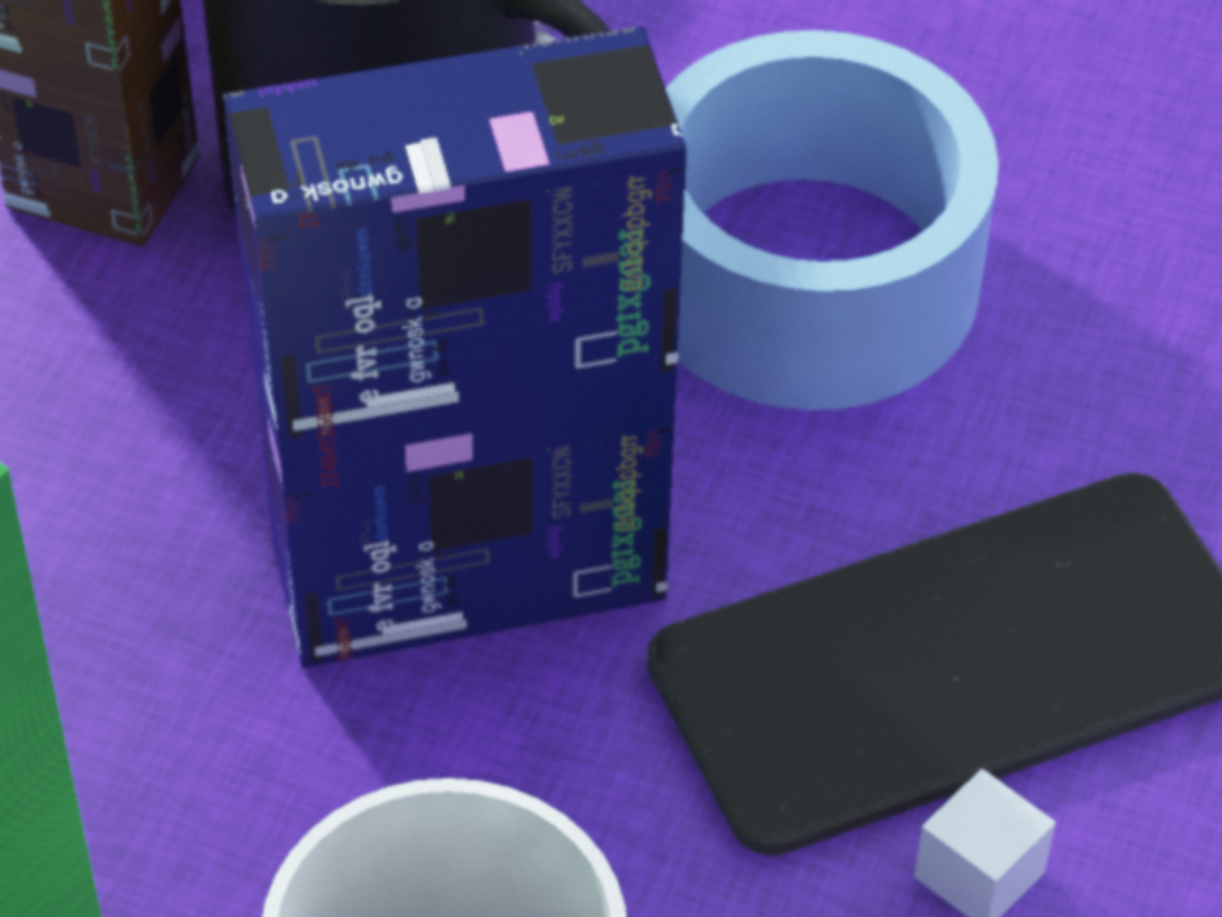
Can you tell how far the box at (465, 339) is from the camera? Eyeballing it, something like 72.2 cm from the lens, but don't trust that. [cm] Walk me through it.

Actual size ≈ 9.9 cm
Edge pixels: (255, 371), (678, 324)
Apparent size = √((678 − 255)² + (371 − 324)²) = 426 px
Focal length ≈ 3390 px
Distance = focal length × actual size ÷ apparent size = 3390 × 9.9 ÷ 426 = 78.8 cm
